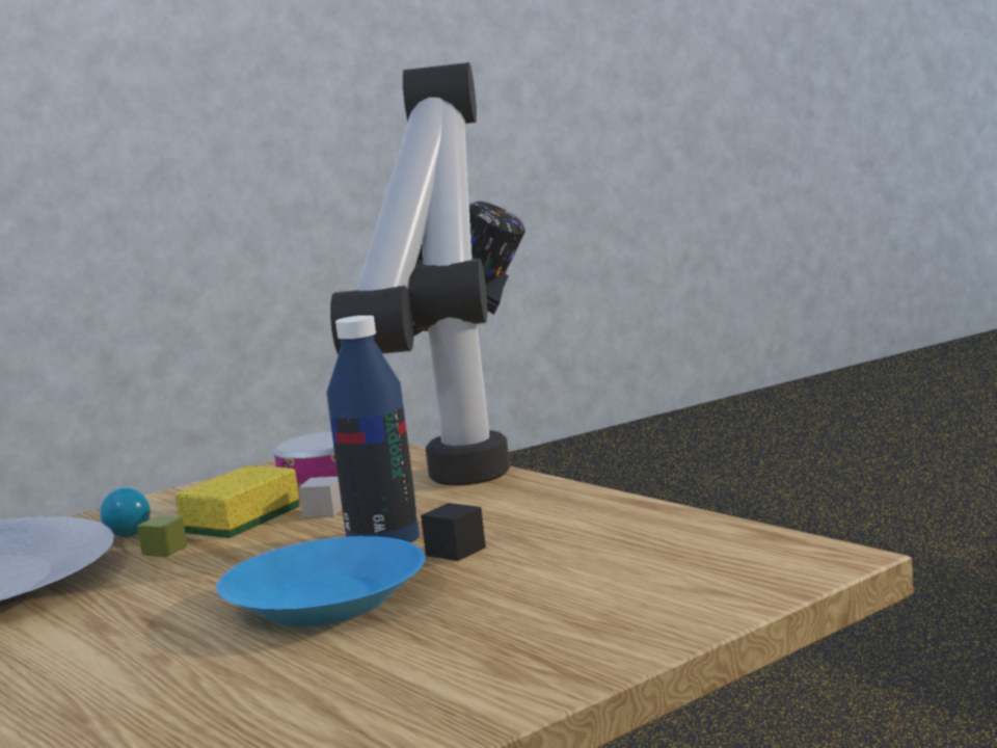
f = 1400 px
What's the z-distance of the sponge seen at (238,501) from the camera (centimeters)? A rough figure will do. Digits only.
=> 121
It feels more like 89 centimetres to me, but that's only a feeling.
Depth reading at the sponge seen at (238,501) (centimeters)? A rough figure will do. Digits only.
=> 121
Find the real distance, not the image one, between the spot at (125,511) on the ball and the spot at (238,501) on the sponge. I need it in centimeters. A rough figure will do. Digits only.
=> 10
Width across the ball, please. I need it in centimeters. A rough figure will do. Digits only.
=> 4
